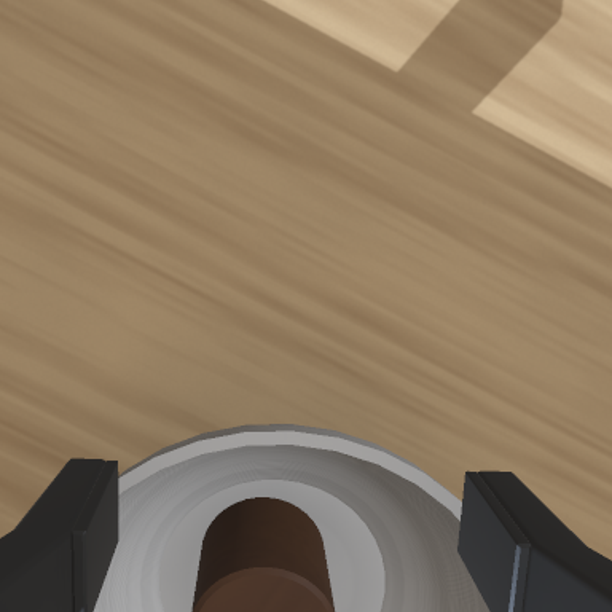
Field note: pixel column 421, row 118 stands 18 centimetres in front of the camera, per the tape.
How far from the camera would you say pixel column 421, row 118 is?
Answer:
18 centimetres
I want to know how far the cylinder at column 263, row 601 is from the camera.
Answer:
15.7 centimetres
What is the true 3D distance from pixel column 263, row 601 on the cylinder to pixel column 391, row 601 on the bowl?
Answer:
5.5 centimetres
